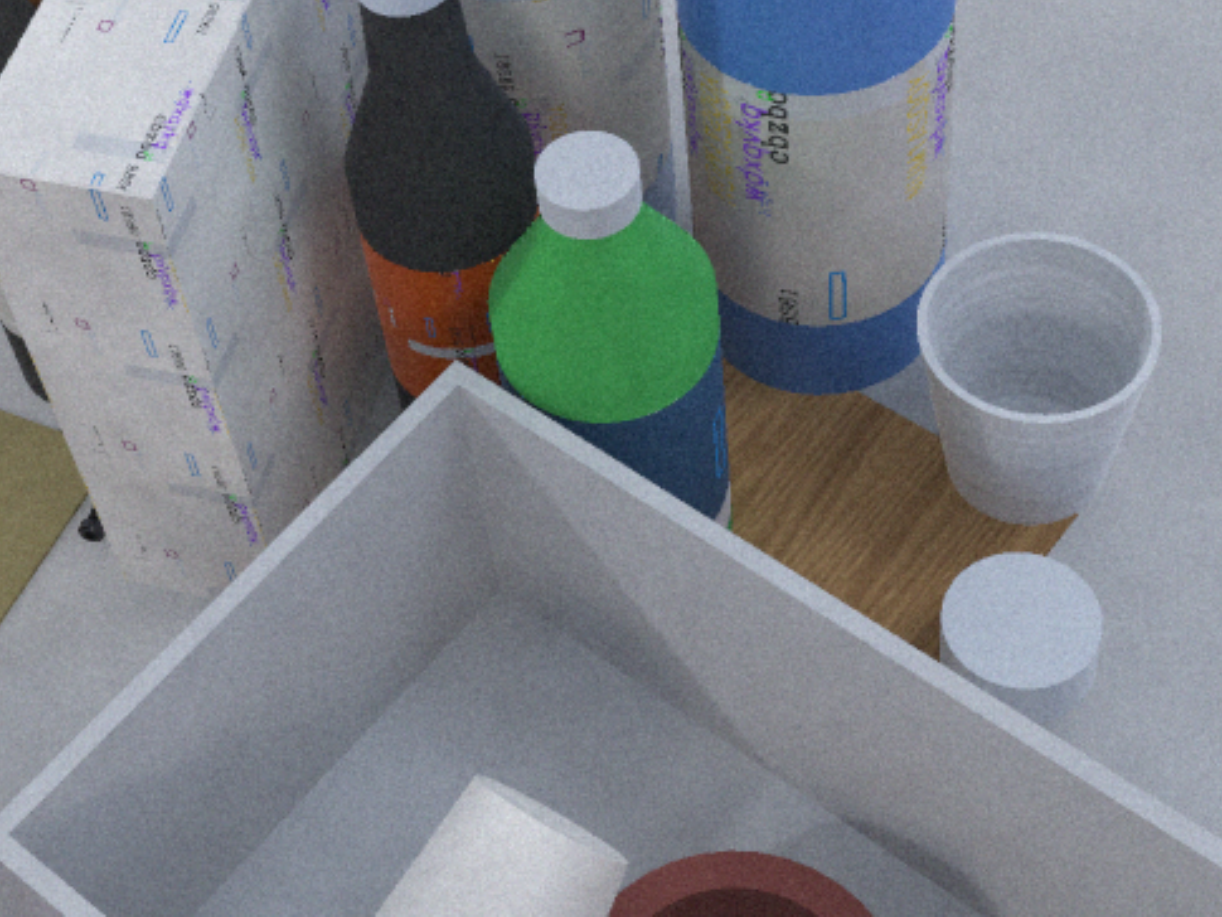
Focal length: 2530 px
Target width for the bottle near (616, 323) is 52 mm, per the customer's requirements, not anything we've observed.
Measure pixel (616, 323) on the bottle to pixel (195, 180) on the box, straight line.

128 mm

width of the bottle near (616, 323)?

68 mm

